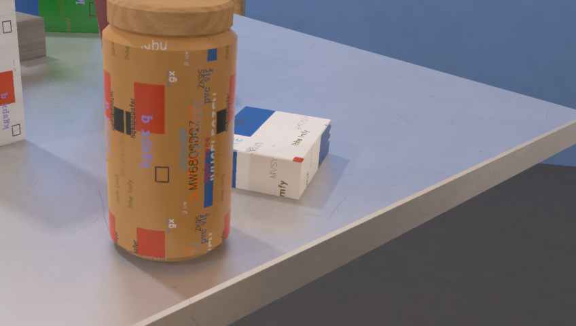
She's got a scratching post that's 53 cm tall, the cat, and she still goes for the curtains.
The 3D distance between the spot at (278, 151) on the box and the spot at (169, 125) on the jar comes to 14 cm.
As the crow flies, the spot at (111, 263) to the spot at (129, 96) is 10 cm.
